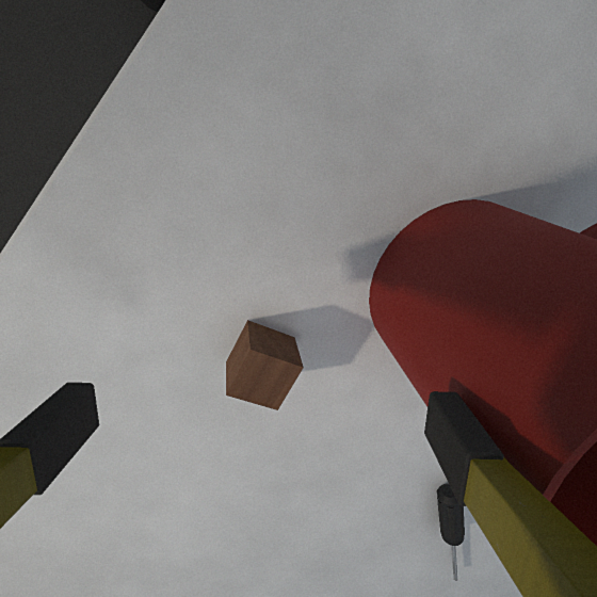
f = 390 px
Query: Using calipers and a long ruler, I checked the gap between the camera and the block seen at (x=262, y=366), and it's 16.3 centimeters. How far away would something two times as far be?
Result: 32.6 centimeters
